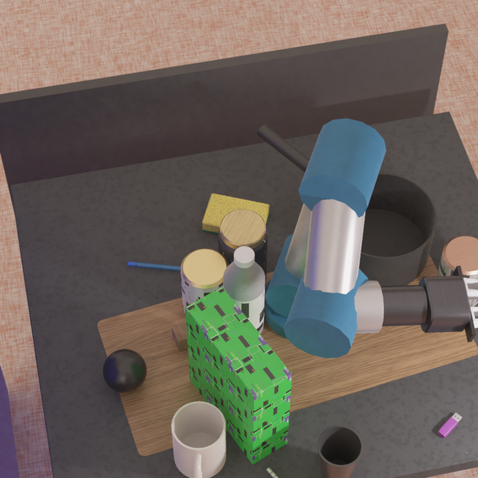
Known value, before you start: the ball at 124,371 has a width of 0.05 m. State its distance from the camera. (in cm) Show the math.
Actual size ≈ 5.0 cm (your figure)
Edge pixels: (103, 370), (146, 370)
Apparent size = 146 - 103 = 43 px
Focal length ≈ 1290 px
Distance from the camera = focal length · actual size / apparent size = 1290 · 5.0 / 43 = 150.0 cm
